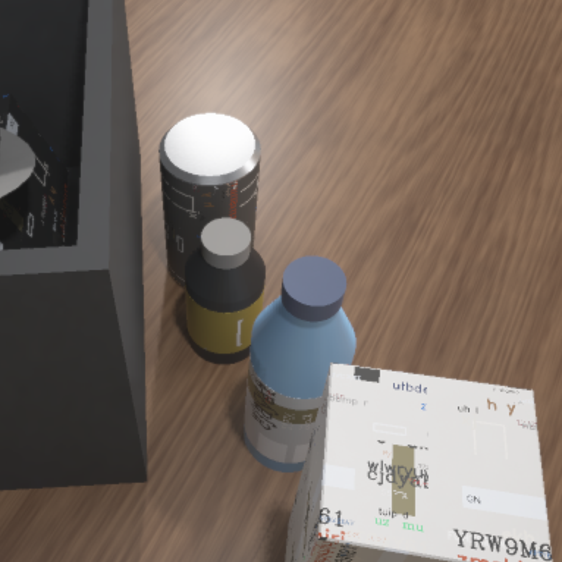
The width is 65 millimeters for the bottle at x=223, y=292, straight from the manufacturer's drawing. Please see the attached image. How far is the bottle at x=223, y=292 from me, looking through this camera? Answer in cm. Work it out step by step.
Real size ≈ 6.5 cm (given)
Endpoints: (185, 291), (263, 291)
Size in pixels = 263 - 185 = 78 px
Focal length ≈ 730 px
Distance from the camera = focal length × real size / size in pixels = 730 × 6.5 / 78 = 60.8 cm
